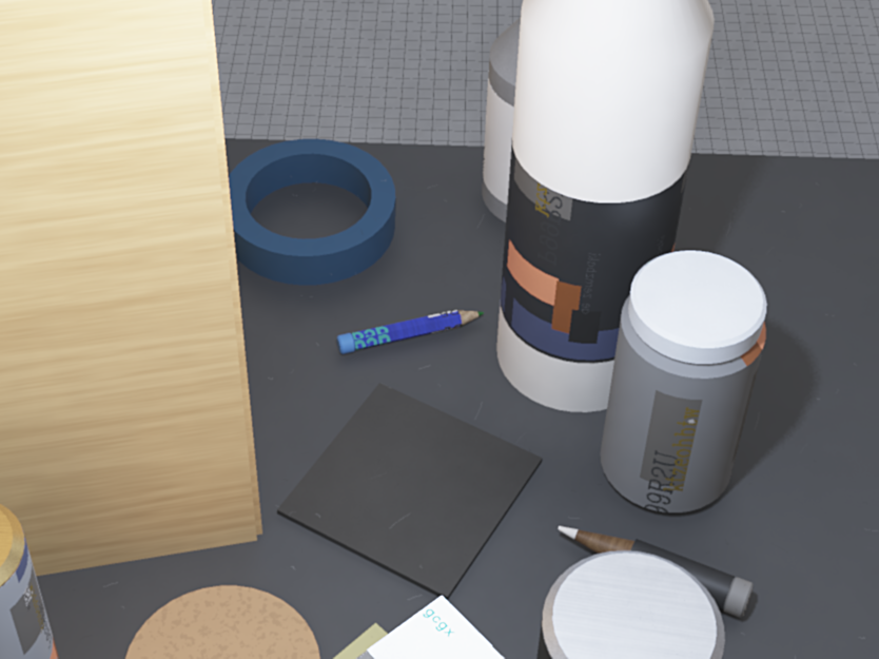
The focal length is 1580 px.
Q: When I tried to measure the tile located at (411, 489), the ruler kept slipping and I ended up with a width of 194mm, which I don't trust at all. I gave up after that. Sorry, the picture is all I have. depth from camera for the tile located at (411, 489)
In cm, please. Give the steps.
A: Actual span ~ 9.9 cm
Edge pixels: (330, 445), (494, 529)
Span in pixels = sqrt((494 - 330)**2 + (529 - 445)**2) = 184 px
Distance from the camera = focal length * actual span / span in pixels = 1580 * 9.9 / 184 = 85.0 cm
